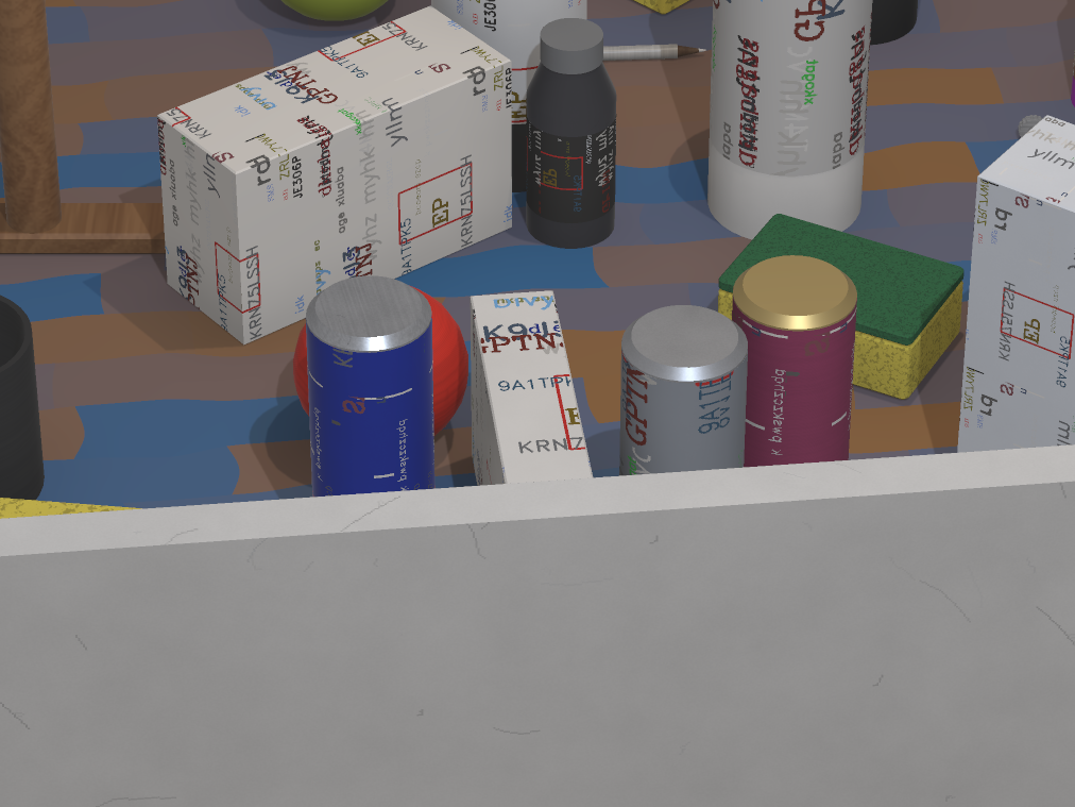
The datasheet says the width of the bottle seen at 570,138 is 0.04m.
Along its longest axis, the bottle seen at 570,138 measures 0.11m.
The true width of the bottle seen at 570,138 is 0.04m.
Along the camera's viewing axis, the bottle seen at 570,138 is 1.9m out.
